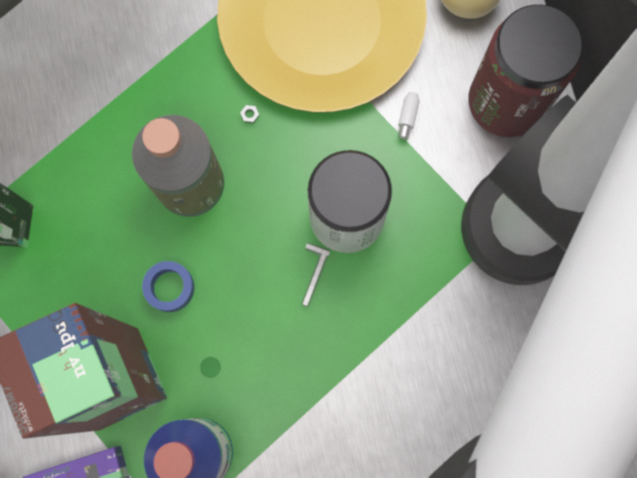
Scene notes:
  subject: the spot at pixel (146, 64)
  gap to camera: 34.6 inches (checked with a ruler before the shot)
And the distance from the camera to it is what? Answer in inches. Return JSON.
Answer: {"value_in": 34.6}
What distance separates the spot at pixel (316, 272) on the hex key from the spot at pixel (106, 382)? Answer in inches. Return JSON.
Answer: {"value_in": 10.8}
